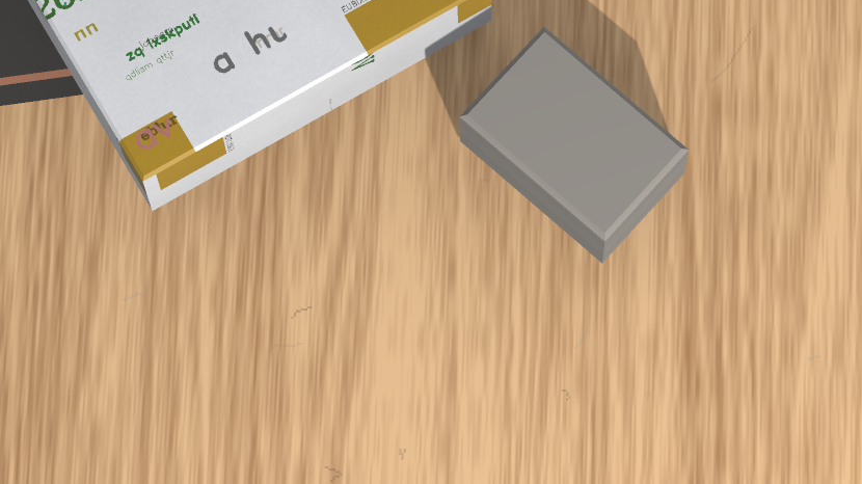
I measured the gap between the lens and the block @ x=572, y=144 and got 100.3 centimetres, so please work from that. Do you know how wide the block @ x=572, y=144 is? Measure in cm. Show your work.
Distance from the camera = 100.3 cm (your figure)
Edges: (496, 78), (650, 210)
Size in the image = √((650 − 496)² + (210 − 78)²) = 203 px
Focal length ≈ 3850 px
Real size = distance from the camera × size in the image / focal length = 100.3 × 203 / 3850 = 5.3 cm
